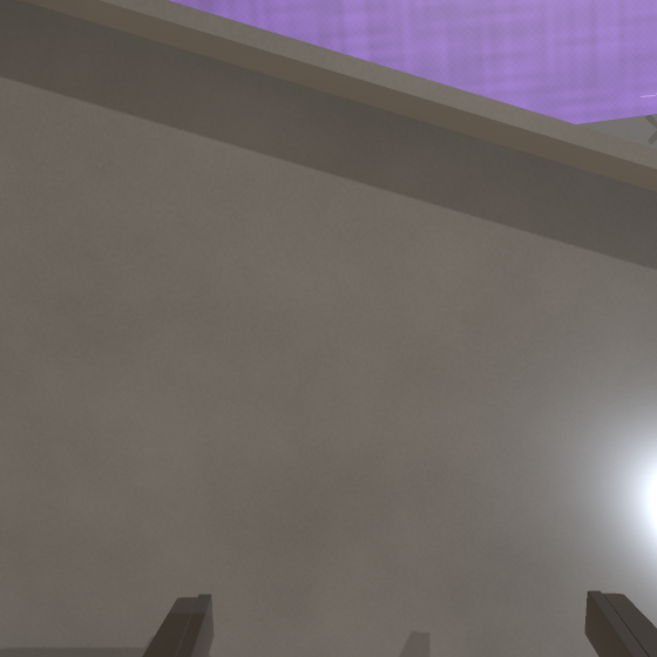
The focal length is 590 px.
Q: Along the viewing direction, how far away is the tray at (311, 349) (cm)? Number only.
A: 15.4
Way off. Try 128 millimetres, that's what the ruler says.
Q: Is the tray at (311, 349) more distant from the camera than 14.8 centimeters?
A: no
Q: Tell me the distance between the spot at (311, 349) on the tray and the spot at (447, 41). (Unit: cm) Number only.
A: 7
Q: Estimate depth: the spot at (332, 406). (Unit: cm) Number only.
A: 13
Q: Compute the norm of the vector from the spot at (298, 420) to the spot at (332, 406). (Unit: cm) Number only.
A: 0.8
